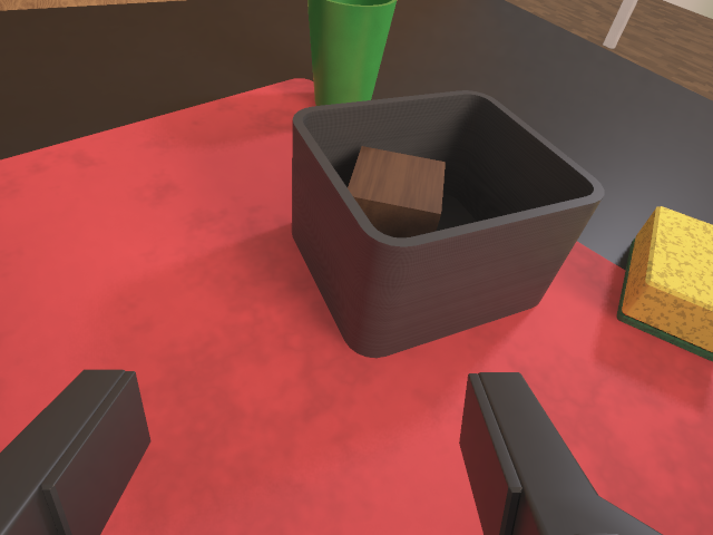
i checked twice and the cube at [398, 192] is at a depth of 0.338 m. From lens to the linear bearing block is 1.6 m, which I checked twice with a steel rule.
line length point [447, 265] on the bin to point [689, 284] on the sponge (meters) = 0.202
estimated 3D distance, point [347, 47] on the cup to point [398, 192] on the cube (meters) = 0.235
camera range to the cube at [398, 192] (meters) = 0.338
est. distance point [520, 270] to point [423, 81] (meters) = 0.425
